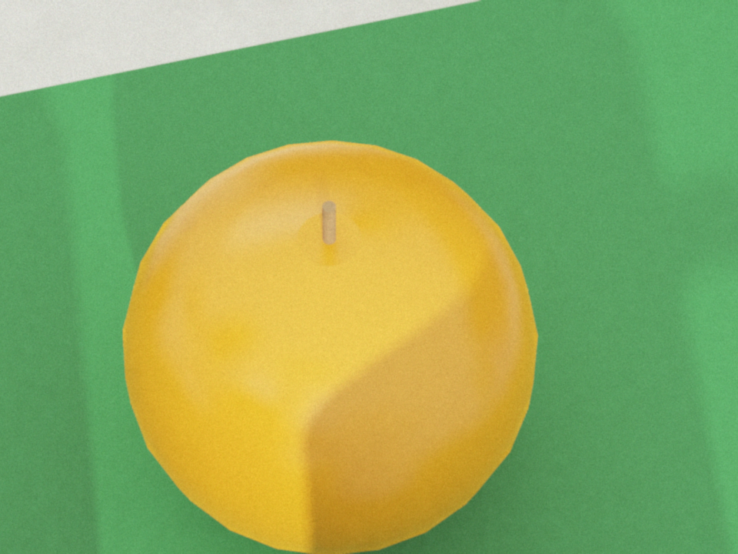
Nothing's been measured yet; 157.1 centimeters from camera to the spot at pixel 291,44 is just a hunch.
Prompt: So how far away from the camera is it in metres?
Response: 0.439

